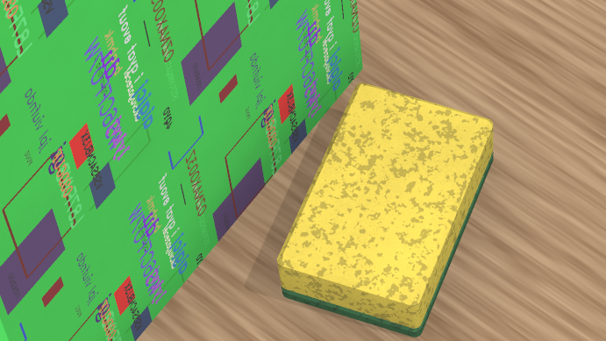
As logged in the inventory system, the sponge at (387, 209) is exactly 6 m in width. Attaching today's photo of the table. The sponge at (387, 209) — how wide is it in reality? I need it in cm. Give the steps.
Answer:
6 m can't be right, so I'll go by the picture.
Distance from the camera: about 87.8 cm
Edges: (314, 178), (460, 238)
Size in the image = sqrt((460 - 314)^2 + (238 - 178)^2) = 158 px
Focal length: about 2330 px
Physical size = distance from the camera * size in the image / focal length = 87.8 * 158 / 2330 = 6.0 cm
